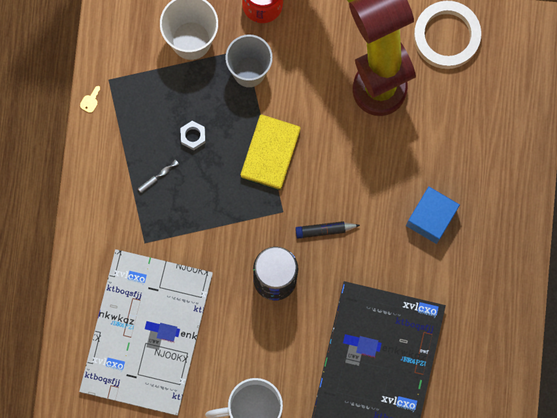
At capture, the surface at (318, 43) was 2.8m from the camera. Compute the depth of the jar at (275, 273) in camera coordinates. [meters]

It's 2.62m away.

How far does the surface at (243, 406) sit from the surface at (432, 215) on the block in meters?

It comes to 0.35m.

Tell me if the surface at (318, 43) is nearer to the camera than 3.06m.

Yes

